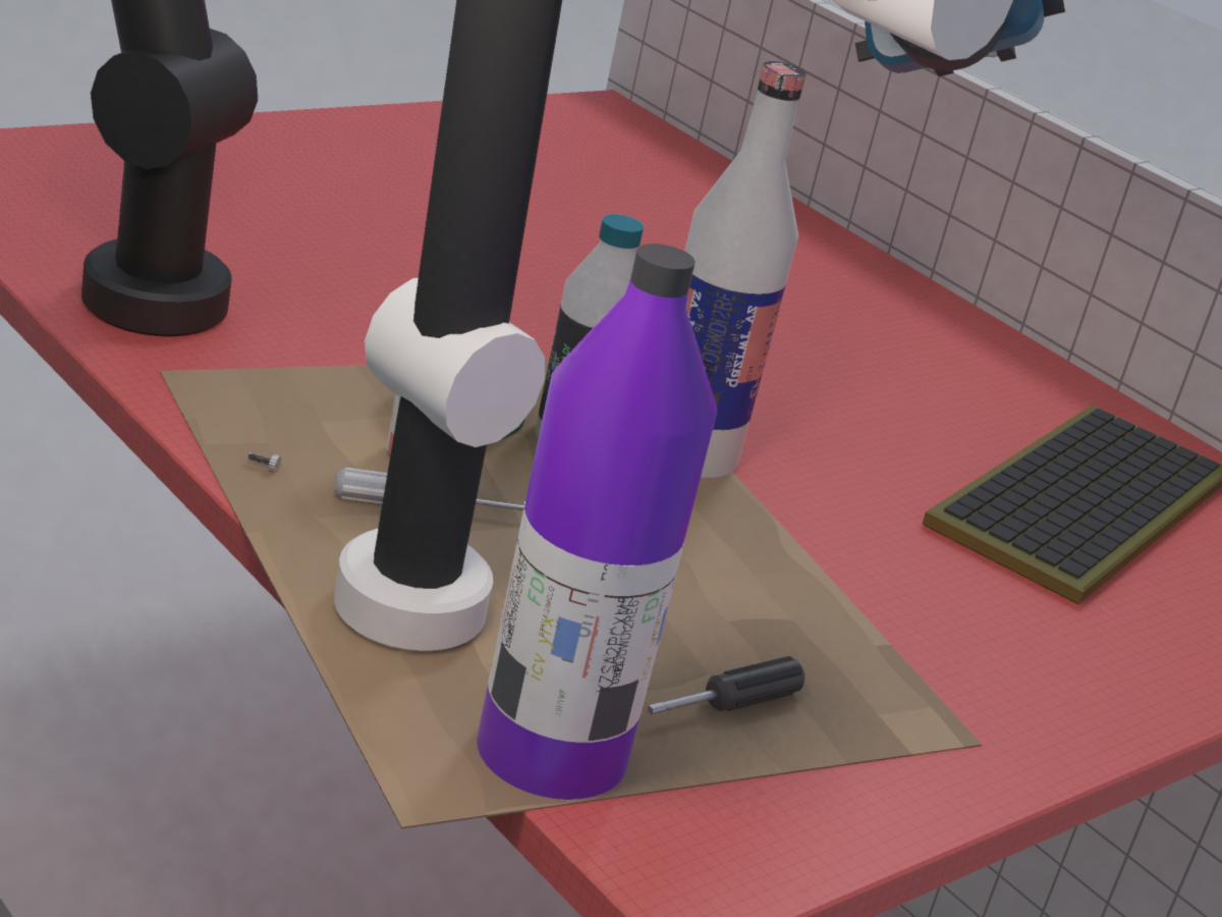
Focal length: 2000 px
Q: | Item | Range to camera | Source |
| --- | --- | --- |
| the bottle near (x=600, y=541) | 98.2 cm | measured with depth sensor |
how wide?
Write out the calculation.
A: Depth = 98.2 cm, as given
Endpoints: (524, 504), (685, 537)
Apparent size = sqrt((685 - 524)^2 + (537 - 504)^2) = 164 px
True size = depth * apparent size / focal length = 98.2 * 164 / 2000 = 8.1 cm
